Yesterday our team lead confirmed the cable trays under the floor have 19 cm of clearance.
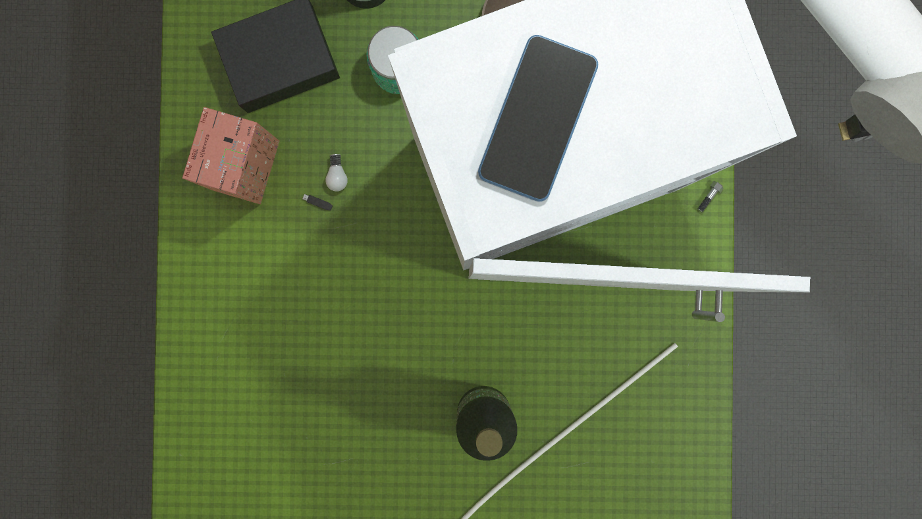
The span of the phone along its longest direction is 14.3 cm.
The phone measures 6.9 cm across.
